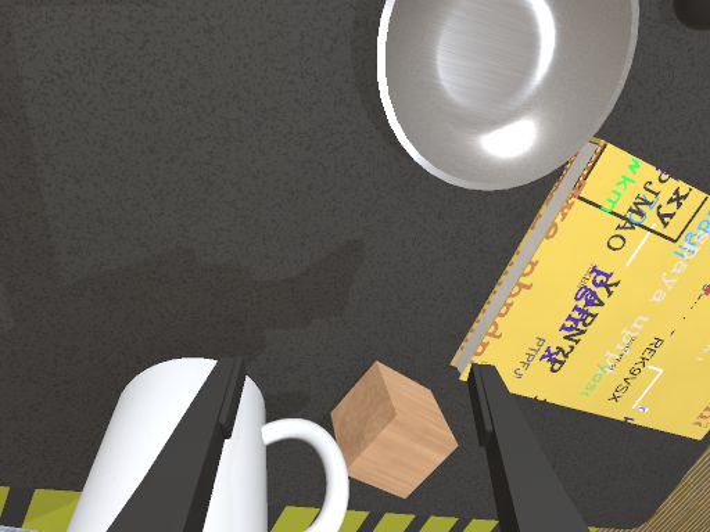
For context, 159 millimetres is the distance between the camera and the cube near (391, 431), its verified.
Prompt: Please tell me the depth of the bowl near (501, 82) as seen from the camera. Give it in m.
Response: 0.143

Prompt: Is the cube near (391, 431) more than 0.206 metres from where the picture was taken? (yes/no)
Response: no

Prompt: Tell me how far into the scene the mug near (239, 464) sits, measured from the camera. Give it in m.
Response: 0.135

